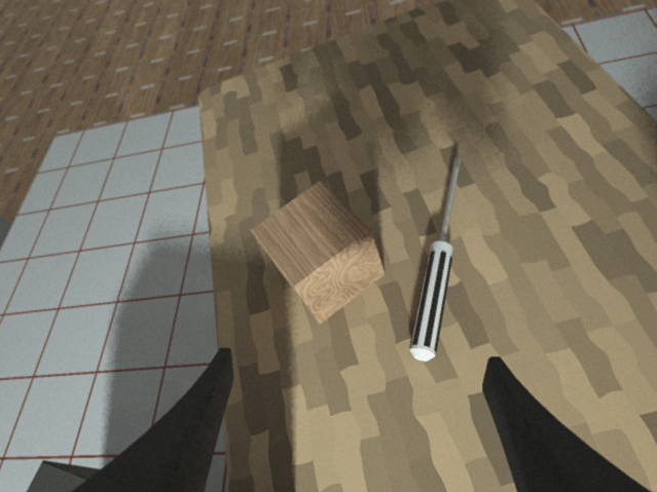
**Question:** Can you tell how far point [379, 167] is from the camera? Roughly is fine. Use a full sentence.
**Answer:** The z-distance from the camera to point [379, 167] is 0.33 meters.

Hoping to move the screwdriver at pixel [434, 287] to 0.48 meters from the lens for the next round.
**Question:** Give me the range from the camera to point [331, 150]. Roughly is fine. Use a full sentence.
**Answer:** Seen from the camera, point [331, 150] lies at a depth of 0.35 meters.

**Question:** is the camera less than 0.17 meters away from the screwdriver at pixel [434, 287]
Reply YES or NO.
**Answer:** NO

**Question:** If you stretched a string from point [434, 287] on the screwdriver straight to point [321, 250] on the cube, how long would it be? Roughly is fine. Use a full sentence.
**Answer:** Taking depth into account, point [434, 287] on the screwdriver and point [321, 250] on the cube are 0.07 meters apart.

